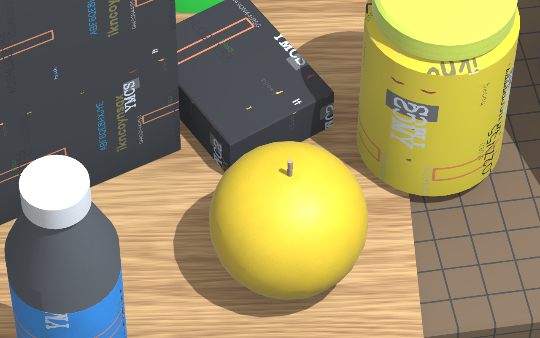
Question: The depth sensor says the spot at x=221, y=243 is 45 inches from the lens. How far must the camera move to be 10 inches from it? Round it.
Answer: That comes to 35 inches.

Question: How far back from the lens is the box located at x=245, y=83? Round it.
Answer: Depth: 49 inches.

